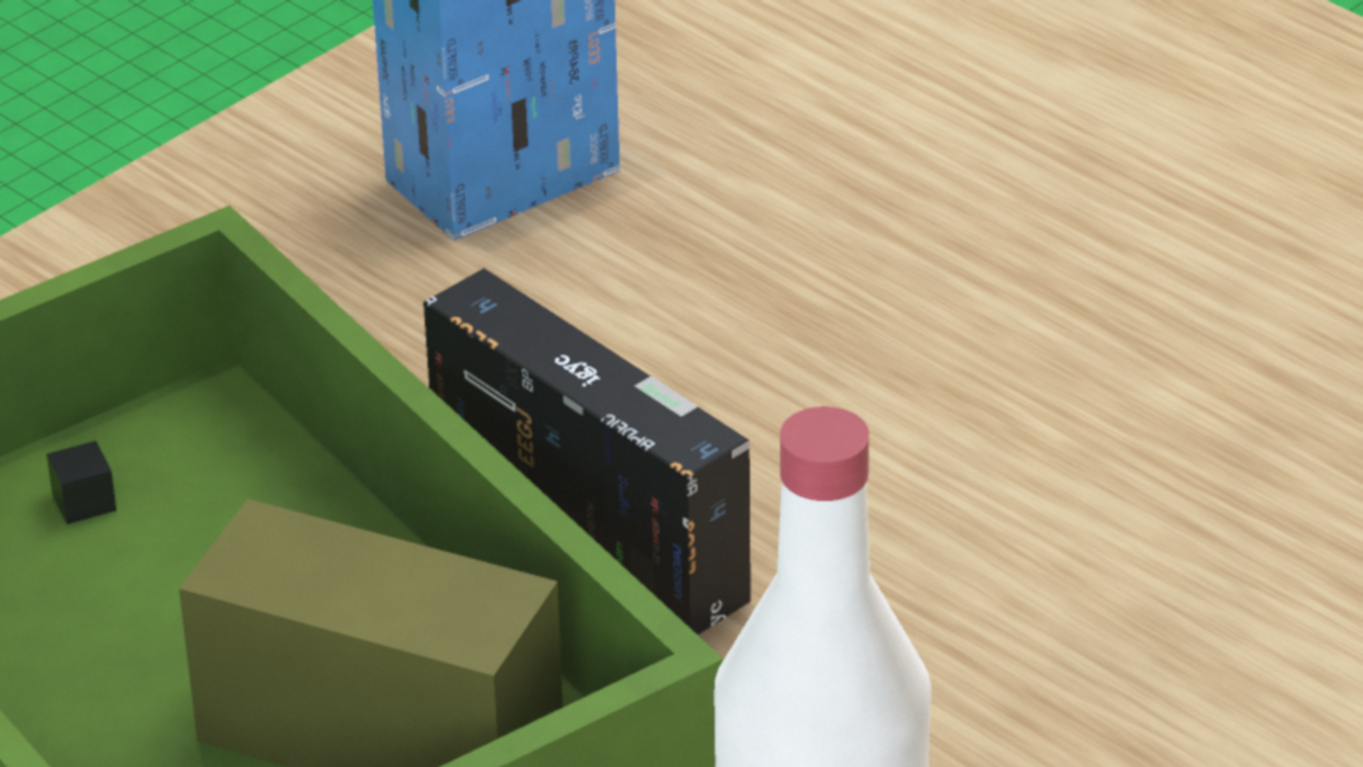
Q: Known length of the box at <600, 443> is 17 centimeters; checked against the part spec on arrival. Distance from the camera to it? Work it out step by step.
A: Real size = 17.0 cm (as stated)
Endpoints: (451, 287), (750, 562)
Size in pixels = sqrt((750 - 451)^2 + (562 - 287)^2) = 406 px
Focal length: about 4370 px
Depth = focal length * real size / size in pixels = 4370 * 17.0 / 406 = 183.0 cm
